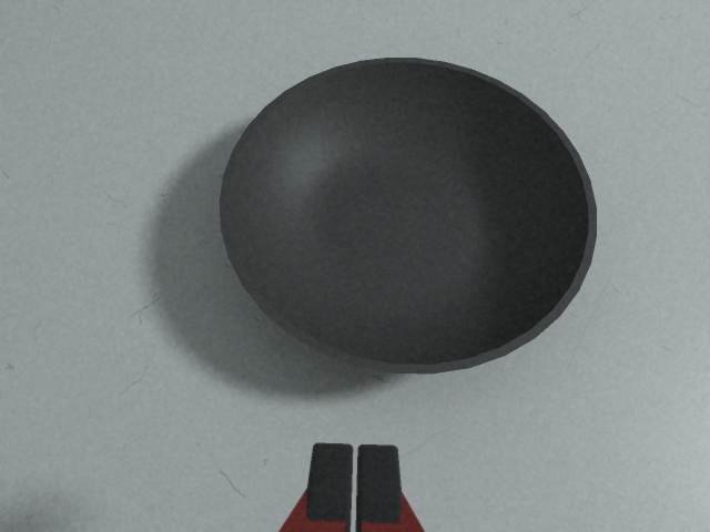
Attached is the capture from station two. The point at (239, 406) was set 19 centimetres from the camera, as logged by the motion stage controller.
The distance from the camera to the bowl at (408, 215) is 22 centimetres.
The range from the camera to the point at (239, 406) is 19 centimetres.
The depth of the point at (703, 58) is 27 centimetres.
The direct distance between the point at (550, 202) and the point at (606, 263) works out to 4 centimetres.
